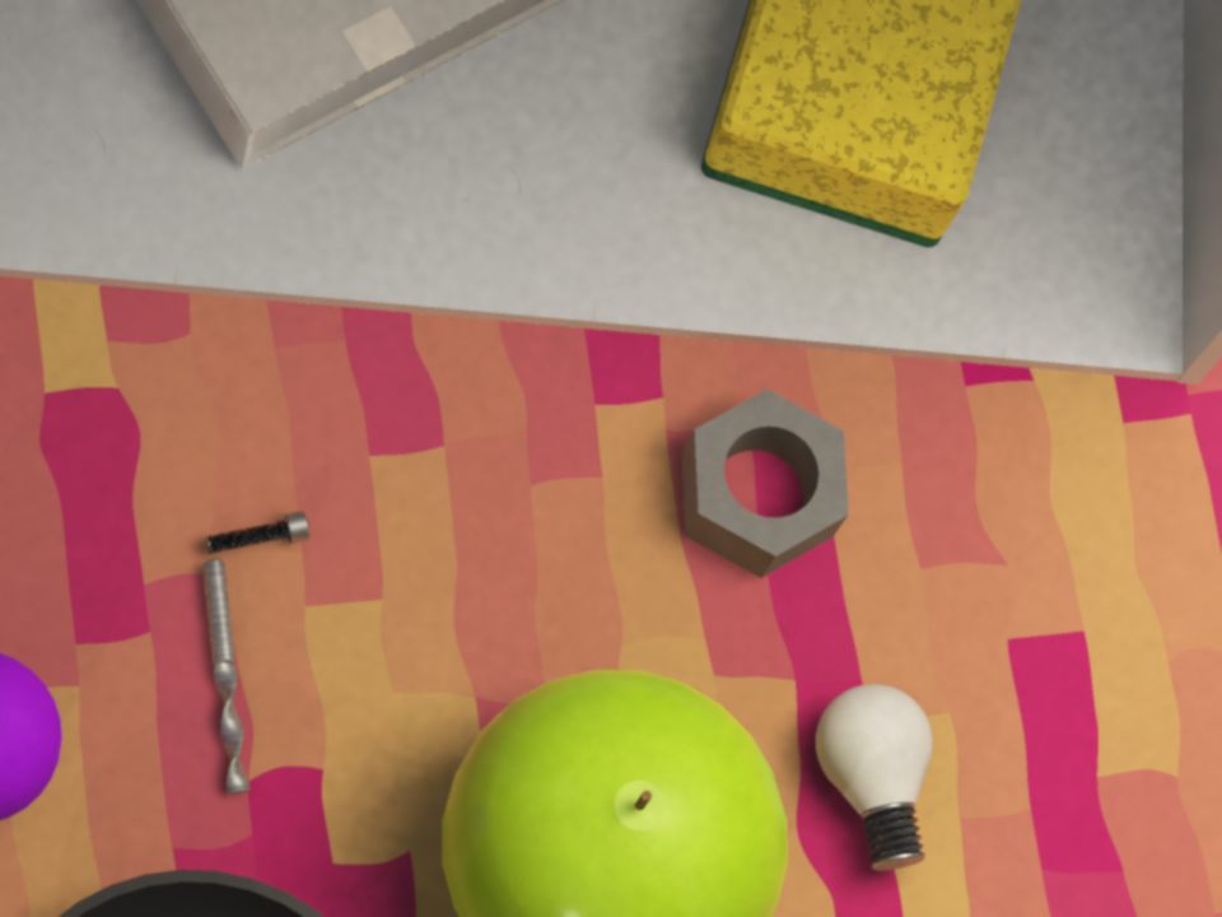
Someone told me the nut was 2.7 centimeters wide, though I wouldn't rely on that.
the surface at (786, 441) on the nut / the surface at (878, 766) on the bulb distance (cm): 9.1
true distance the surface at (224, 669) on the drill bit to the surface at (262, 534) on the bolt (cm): 3.6
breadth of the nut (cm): 4.4
